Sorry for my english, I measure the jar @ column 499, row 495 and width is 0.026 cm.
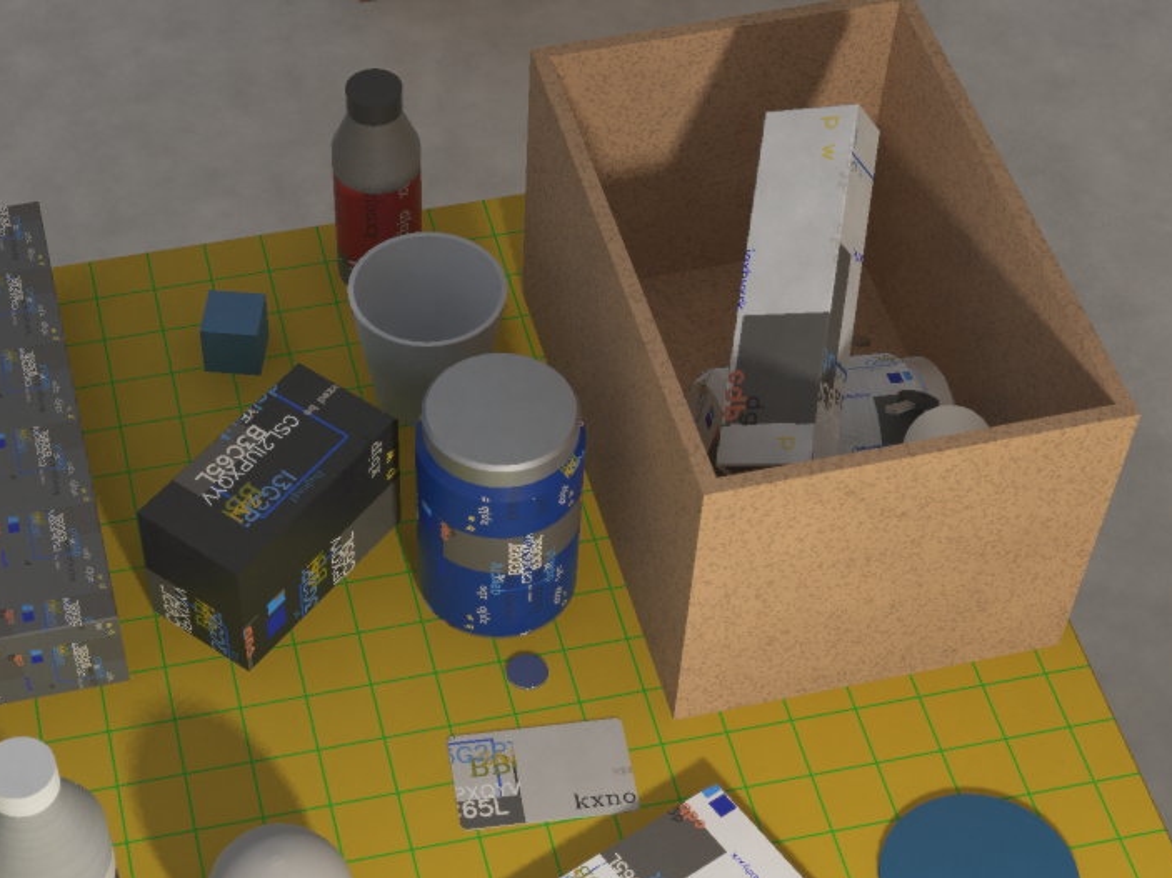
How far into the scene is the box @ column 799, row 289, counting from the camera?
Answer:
It's about 108.7 cm away.
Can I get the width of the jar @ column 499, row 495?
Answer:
About 7.7 cm, going by the photo. Is 0.026 cm a typo?
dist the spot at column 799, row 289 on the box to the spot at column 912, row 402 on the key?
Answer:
Approximately 8.3 cm.
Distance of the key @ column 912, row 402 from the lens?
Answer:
Maybe 112 cm.
